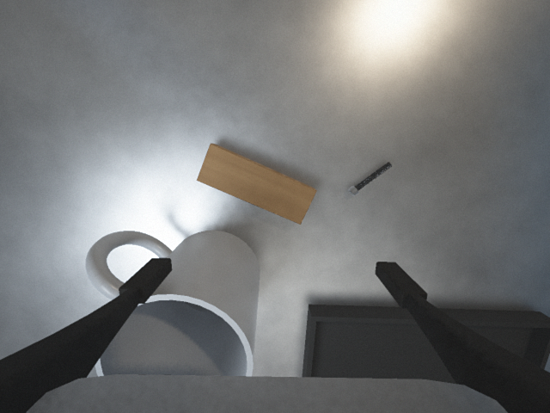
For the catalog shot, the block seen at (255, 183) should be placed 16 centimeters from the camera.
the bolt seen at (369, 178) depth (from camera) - 20 centimeters
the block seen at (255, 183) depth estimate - 19 centimeters
